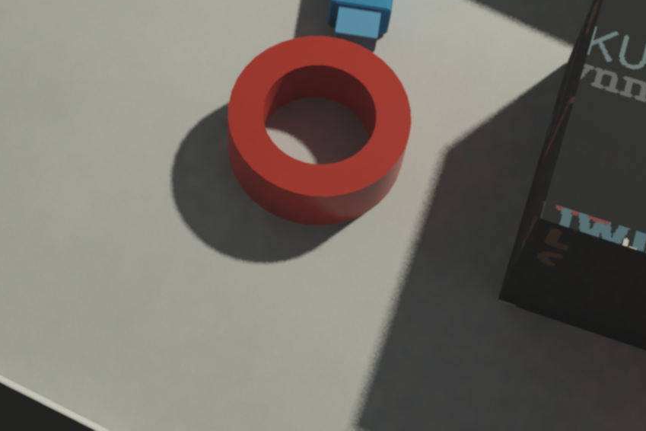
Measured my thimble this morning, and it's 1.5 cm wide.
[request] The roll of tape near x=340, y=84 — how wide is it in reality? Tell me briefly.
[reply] The span of the roll of tape near x=340, y=84 from edge to edge is 5.1 cm.
